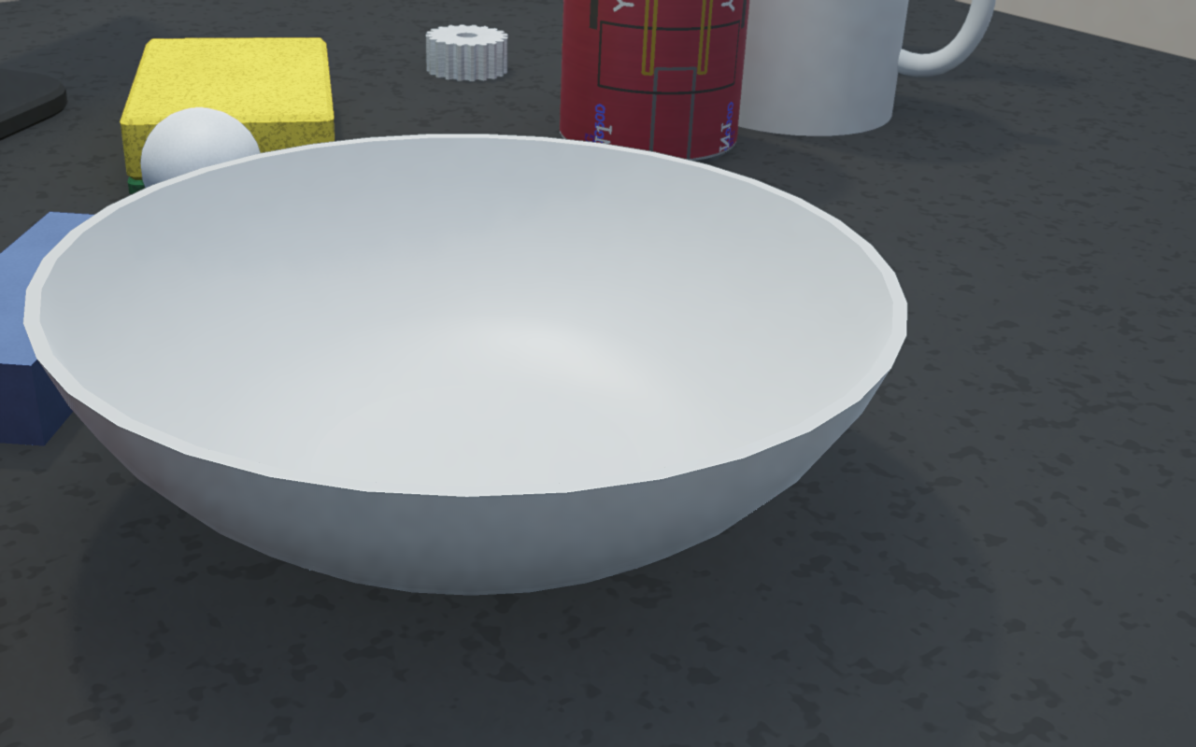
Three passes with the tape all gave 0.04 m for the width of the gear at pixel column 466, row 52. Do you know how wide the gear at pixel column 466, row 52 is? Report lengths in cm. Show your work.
Actual size = 4.0 cm (given)
No estimate is needed, so the answer is 4.0 cm.
